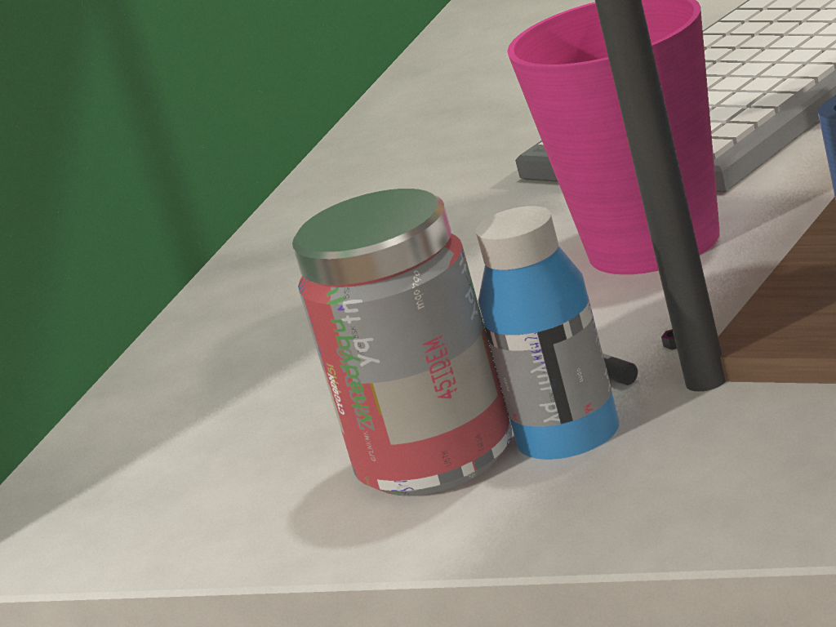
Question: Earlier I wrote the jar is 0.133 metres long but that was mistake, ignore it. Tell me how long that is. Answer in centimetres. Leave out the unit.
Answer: 12.1

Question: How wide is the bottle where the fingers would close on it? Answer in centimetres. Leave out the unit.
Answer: 4.2

